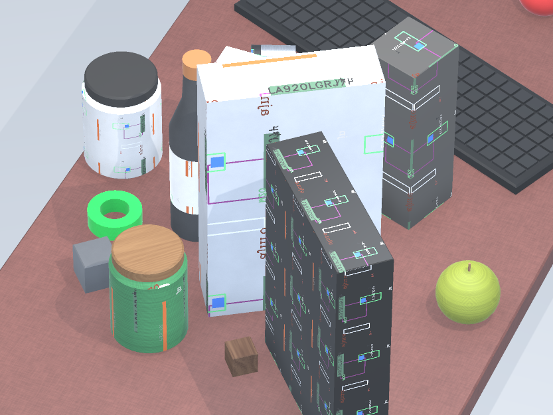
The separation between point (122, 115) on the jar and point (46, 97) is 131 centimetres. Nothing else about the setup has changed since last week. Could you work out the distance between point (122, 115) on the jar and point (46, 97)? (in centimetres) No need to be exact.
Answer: 131 centimetres
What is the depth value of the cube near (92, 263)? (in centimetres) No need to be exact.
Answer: 449 centimetres
